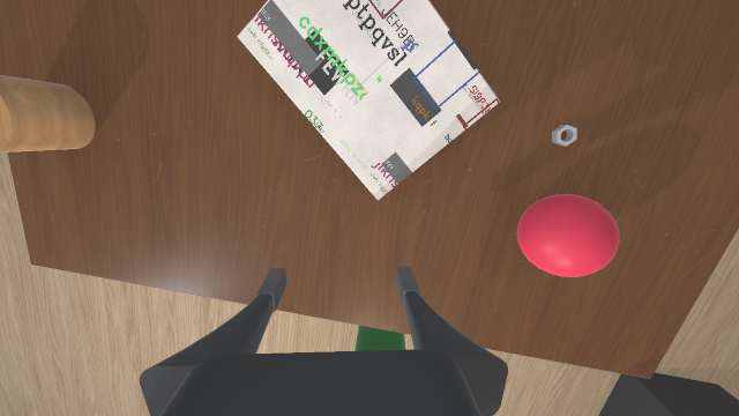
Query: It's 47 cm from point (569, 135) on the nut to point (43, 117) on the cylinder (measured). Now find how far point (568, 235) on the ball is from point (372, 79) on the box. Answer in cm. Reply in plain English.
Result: Straight-line distance, point (372, 79) on the box to point (568, 235) on the ball: 19.1 cm.
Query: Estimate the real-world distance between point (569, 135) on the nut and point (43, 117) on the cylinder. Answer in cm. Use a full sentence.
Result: A straight line from point (569, 135) on the nut to point (43, 117) on the cylinder would be 47 cm long.
